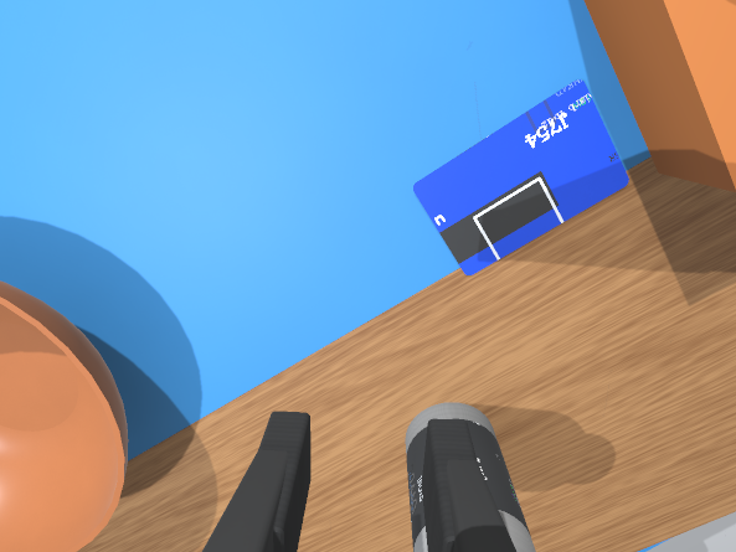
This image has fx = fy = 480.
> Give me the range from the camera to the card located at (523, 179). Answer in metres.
0.222 meters
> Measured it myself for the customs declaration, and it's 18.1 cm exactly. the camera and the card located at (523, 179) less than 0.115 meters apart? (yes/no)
no
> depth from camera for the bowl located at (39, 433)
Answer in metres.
0.223 meters
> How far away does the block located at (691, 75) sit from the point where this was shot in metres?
0.13 meters
